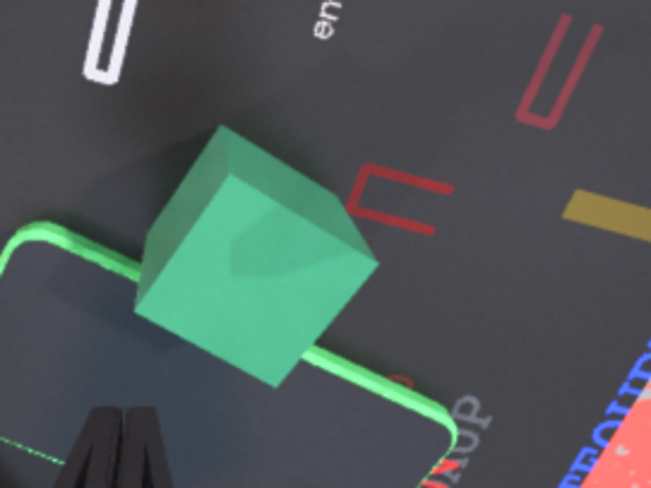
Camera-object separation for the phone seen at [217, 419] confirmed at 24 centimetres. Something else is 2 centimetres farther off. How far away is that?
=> 26 centimetres.
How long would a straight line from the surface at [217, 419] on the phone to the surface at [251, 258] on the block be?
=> 10.3 centimetres.
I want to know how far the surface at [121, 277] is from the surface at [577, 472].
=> 22.2 centimetres.
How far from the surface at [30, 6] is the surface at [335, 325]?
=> 16.6 centimetres.
